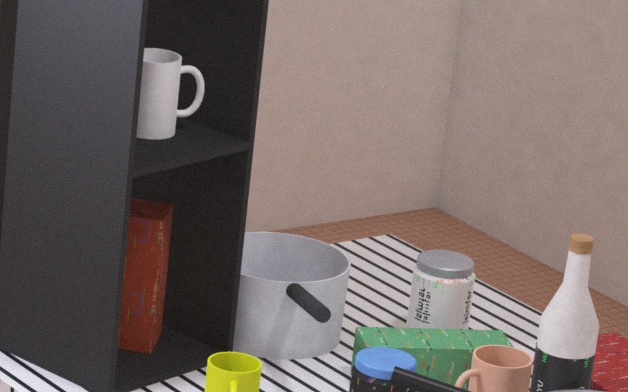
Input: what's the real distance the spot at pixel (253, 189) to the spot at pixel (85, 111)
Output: I get 3.46 m.
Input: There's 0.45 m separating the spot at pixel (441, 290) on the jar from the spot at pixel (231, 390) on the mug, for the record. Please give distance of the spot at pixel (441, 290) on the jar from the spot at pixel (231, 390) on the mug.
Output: The answer is 0.45 m.
